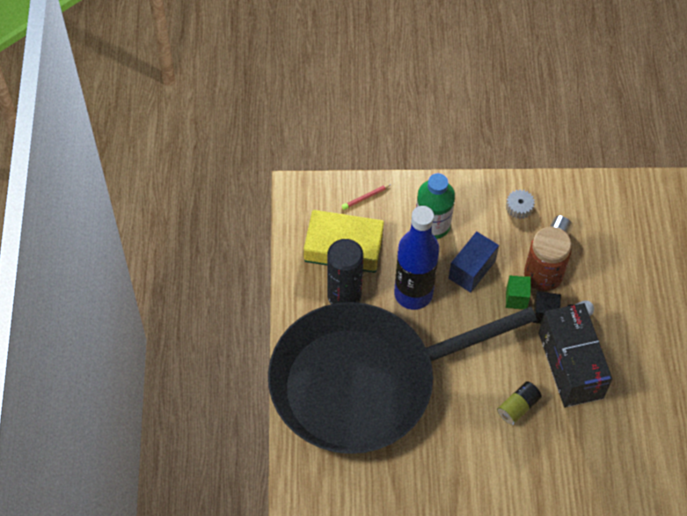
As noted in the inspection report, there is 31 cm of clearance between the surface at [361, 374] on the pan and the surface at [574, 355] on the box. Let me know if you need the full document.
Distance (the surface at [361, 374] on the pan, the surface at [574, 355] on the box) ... 31 cm
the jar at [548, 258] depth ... 201 cm
